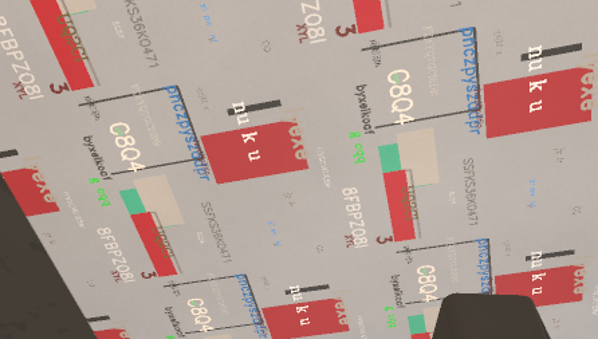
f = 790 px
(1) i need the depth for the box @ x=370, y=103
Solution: 7.4 inches
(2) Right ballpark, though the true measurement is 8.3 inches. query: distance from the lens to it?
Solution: 8.3 inches
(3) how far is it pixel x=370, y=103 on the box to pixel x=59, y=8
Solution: 3.3 inches
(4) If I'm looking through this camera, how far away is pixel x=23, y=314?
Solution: 14.3 inches
